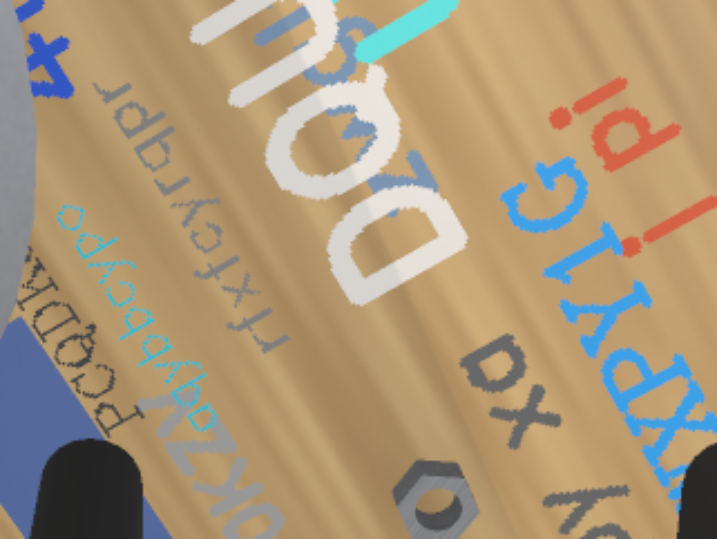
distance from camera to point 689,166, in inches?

8.4 inches

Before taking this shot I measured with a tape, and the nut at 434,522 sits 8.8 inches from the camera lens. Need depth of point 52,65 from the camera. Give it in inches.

7.9 inches

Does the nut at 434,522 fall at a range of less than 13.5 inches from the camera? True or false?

True

